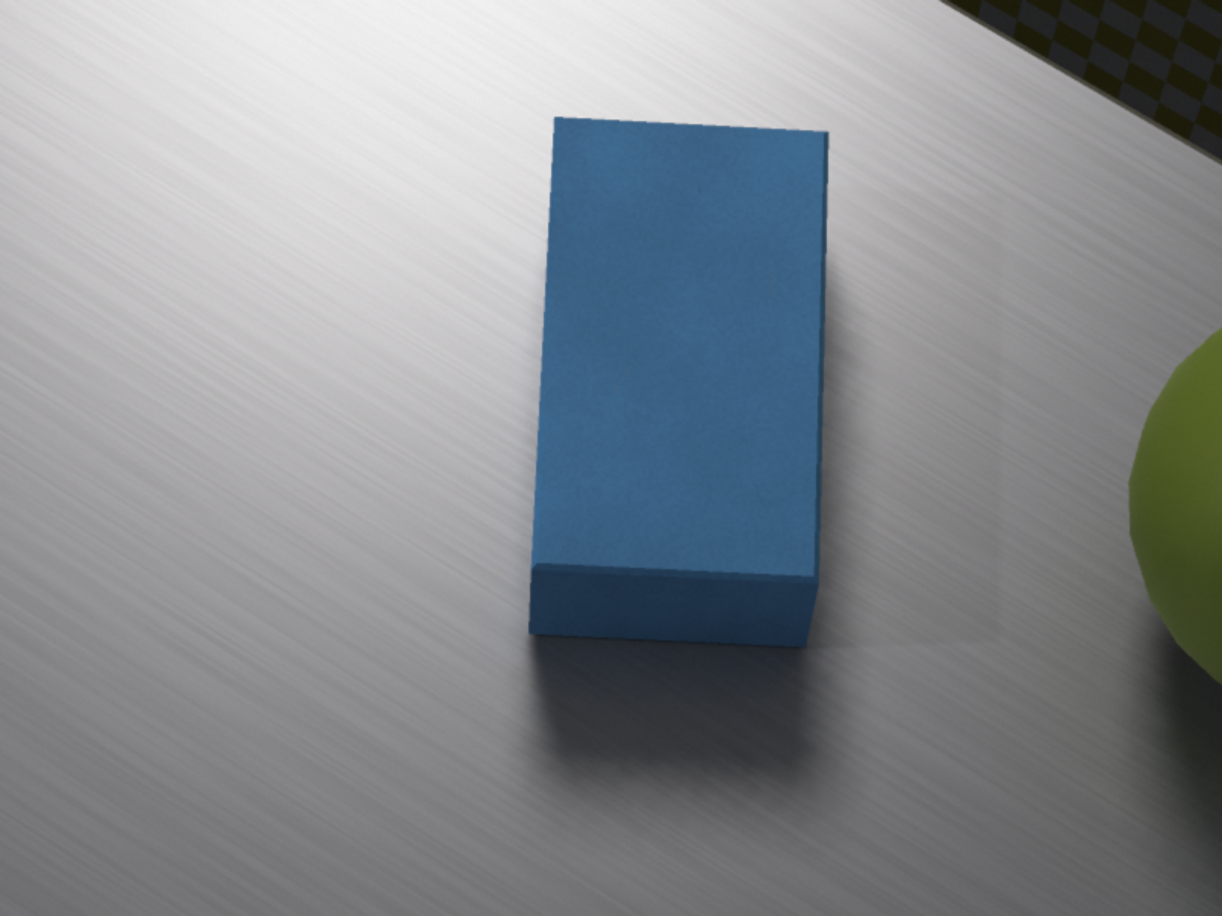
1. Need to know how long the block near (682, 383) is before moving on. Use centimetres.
8
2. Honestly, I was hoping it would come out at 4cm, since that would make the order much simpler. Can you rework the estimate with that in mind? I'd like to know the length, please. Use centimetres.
8
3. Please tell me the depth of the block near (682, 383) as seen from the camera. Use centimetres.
66
